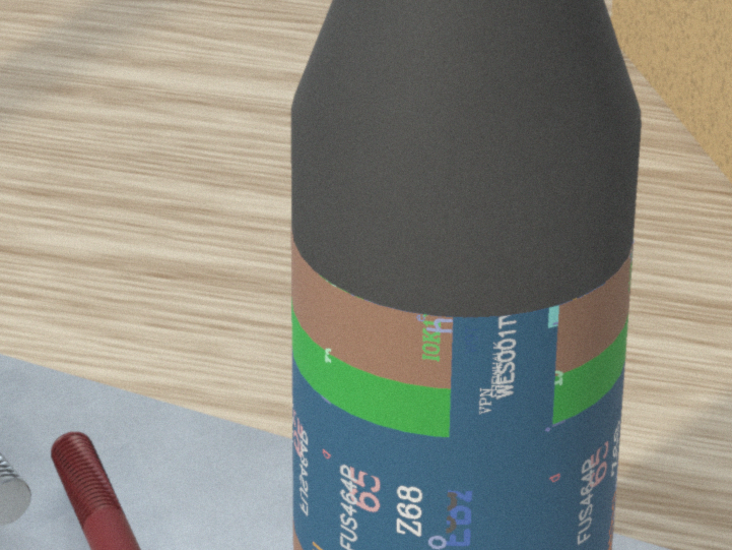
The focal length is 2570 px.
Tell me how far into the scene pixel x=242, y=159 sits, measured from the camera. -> 73.2 centimeters
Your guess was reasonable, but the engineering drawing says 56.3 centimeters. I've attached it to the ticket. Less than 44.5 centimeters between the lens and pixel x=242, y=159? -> no
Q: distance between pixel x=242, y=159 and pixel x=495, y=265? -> 24.5 centimeters
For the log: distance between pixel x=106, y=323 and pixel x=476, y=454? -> 18 centimeters
